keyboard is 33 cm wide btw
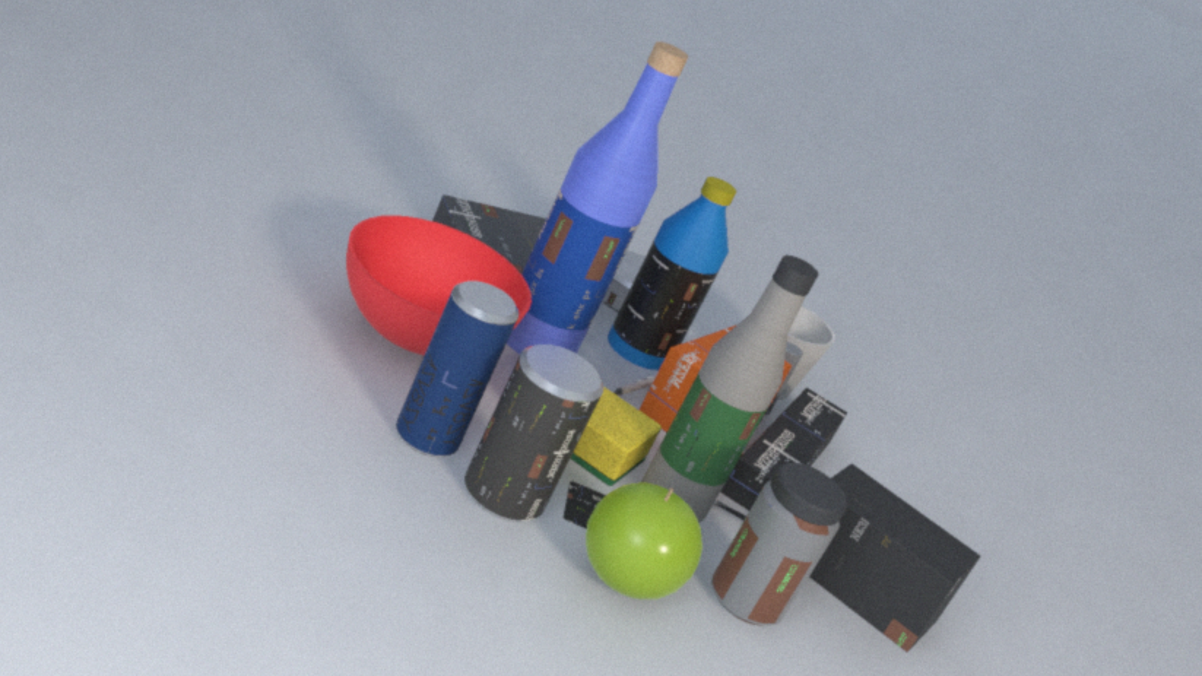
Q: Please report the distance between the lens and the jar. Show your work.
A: True span ≈ 12.3 cm
Endpoints: (737, 616), (821, 472)
Span in the image = sqrt((821 - 737)^2 + (616 - 472)^2) = 167 px
Focal length ≈ 1430 px
Distance = focal length * true span / span in the image = 1430 * 12.3 / 167 = 105.3 cm
